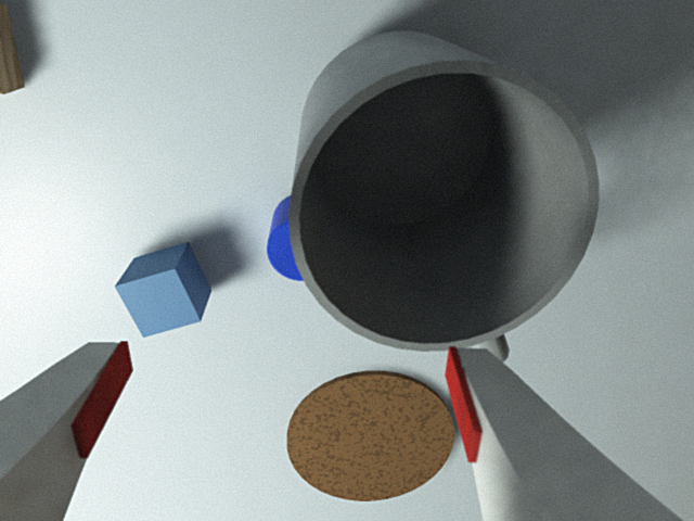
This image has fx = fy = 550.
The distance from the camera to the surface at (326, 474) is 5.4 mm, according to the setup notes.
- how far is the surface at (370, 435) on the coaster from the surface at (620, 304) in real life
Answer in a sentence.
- It's about 156 mm.
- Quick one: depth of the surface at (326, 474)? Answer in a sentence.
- It looks closer to 332 mm, so I'd double-check that 5.4 mm.
